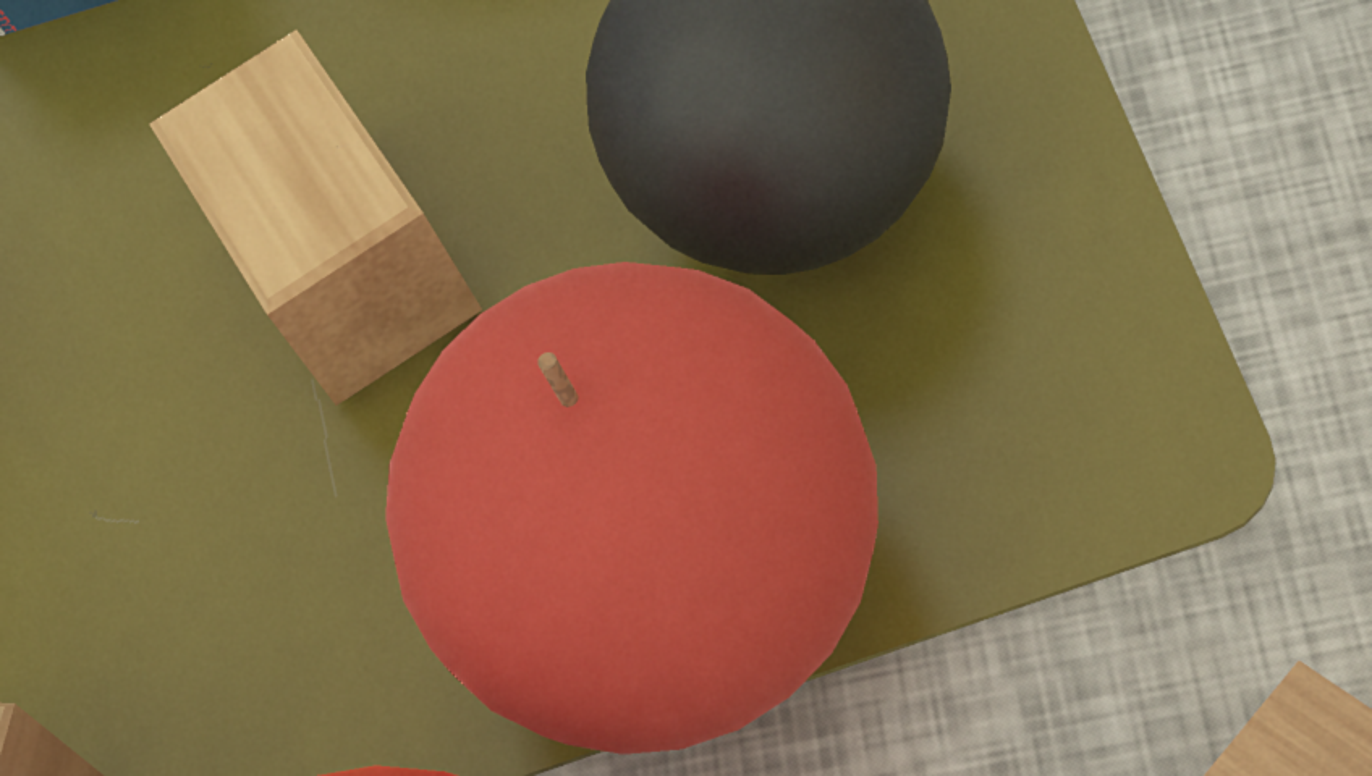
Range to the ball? 36.8 centimeters
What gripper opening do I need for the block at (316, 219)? 2.9 centimeters
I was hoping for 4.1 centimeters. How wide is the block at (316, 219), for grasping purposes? 2.9 centimeters
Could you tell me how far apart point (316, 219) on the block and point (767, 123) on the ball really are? 7.8 centimeters
